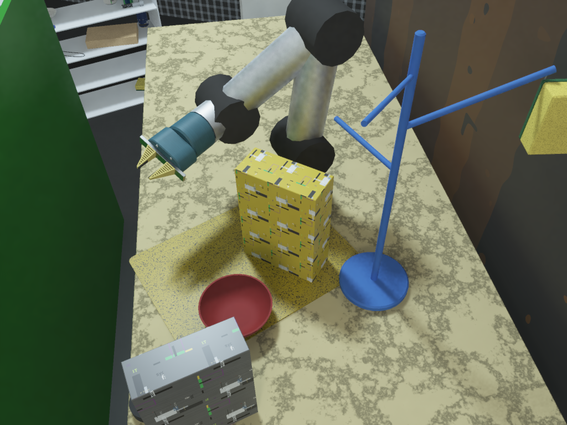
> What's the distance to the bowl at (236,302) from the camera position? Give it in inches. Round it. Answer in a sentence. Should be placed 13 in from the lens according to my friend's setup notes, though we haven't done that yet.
The bowl at (236,302) sits about 37 in away.
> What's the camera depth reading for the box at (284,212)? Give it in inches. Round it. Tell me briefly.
Looks like 35 in.
